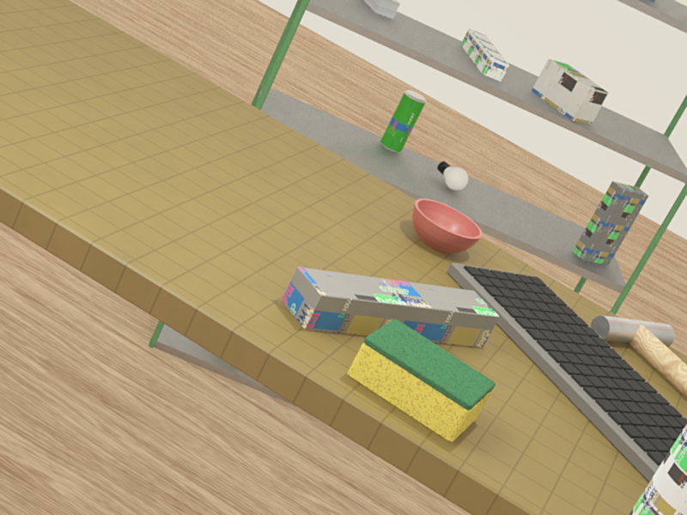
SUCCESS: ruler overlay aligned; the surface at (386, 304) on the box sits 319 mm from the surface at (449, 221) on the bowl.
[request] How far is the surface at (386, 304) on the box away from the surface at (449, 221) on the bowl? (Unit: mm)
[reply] 319 mm.
